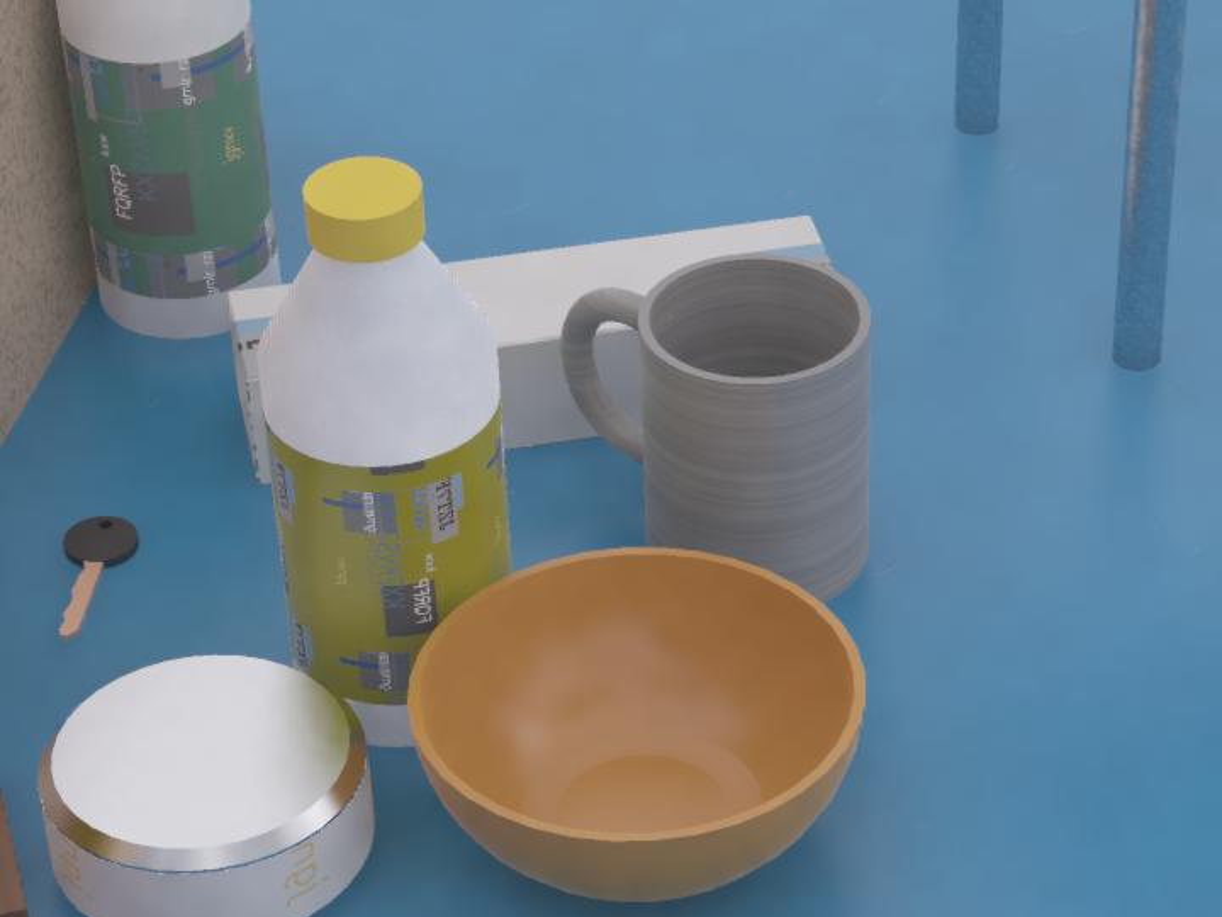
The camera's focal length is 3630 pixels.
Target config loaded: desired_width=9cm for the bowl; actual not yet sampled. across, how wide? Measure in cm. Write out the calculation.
Distance ≈ 93.5 cm
Opposite edges: (411, 724), (861, 724)
Size in the image = 861 - 411 = 450 px
Actual size = distance * size in the image / focal length = 93.5 * 450 / 3630 = 11.6 cm
